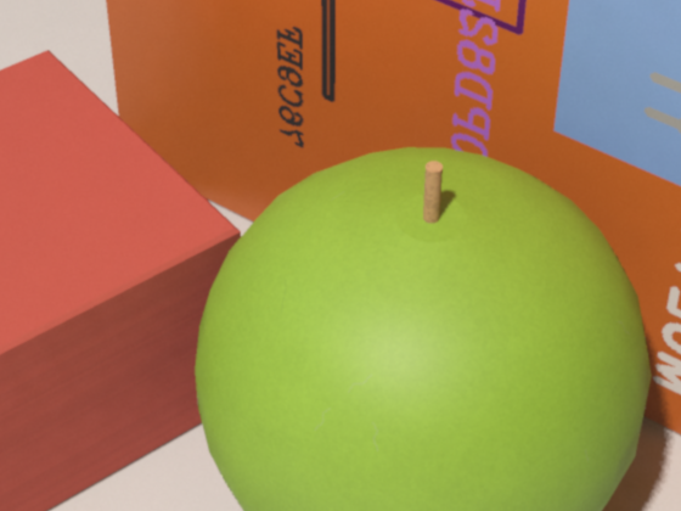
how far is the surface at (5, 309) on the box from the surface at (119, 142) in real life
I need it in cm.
approx. 4.3 centimeters
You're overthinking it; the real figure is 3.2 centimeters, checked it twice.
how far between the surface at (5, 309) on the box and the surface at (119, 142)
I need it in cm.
3.2 centimeters
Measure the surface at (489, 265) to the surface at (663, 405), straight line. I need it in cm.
approx. 5.6 centimeters
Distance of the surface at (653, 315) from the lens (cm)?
approx. 22 centimeters
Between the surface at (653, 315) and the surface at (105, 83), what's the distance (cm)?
approx. 10.9 centimeters
